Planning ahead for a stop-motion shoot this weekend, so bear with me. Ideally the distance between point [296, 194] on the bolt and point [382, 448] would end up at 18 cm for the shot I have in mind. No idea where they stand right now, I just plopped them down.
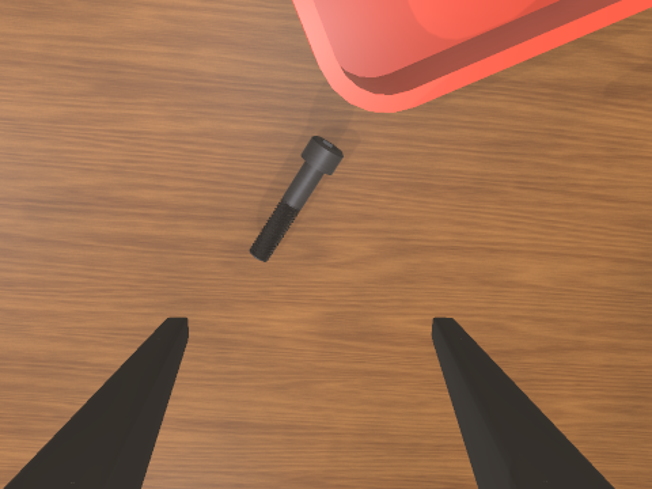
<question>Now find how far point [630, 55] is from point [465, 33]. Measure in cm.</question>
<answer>about 7.2 cm</answer>
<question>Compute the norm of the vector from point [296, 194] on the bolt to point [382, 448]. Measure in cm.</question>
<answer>about 15.3 cm</answer>
